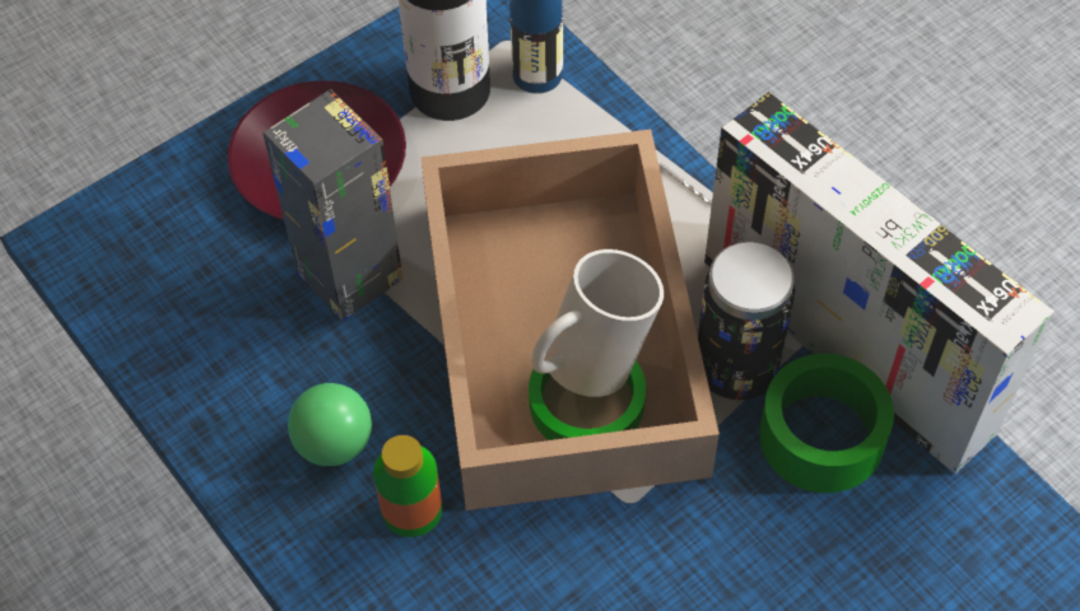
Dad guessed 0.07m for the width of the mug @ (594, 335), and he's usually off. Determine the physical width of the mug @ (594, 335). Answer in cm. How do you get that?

Distance from the camera ≈ 131.1 cm
Opposite edges: (562, 303), (642, 343)
Apparent size = √((642 − 562)² + (343 − 303)²) = 89 px
Focal length ≈ 1690 px
Real size = distance from the camera × apparent size / focal length = 131.1 × 89 / 1690 = 6.9 cm
